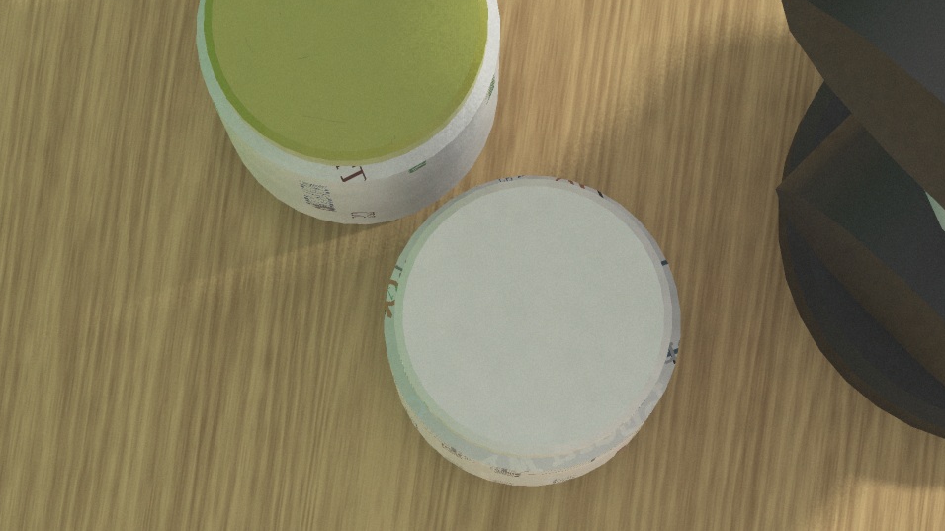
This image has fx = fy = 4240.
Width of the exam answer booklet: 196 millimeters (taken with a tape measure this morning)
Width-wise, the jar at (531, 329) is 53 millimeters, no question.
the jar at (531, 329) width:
53 millimeters
